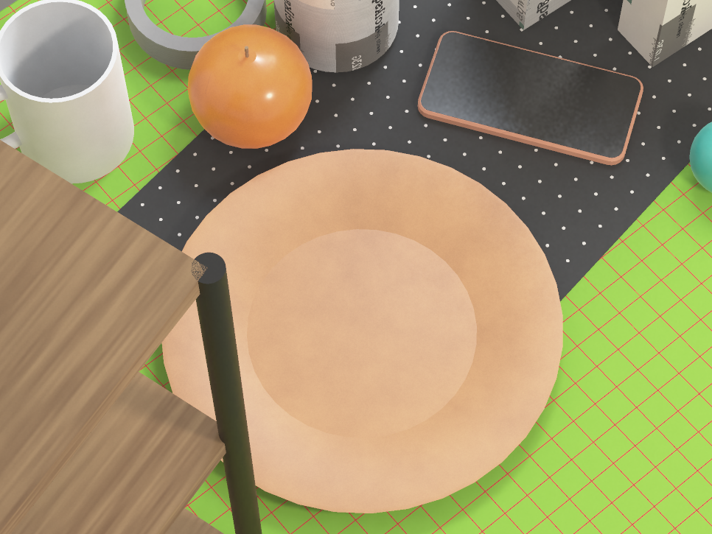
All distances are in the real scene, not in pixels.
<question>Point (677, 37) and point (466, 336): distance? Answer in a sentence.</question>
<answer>The vector from point (677, 37) to point (466, 336) has a length of 0.26 m.</answer>
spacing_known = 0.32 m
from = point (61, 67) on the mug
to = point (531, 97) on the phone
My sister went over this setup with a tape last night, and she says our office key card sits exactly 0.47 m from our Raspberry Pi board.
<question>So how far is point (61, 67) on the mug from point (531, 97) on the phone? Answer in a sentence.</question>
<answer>The segment joining point (61, 67) on the mug and point (531, 97) on the phone has a length of 0.32 m.</answer>
